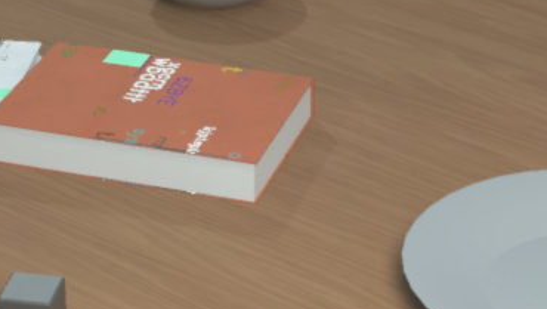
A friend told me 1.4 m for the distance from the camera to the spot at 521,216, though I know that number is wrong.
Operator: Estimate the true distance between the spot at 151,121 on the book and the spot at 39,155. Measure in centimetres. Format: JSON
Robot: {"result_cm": 8}
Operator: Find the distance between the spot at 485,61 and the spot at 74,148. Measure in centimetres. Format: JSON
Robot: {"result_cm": 33}
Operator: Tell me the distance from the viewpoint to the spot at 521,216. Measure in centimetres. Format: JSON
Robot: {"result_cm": 132}
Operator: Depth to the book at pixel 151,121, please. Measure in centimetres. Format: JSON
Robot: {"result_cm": 139}
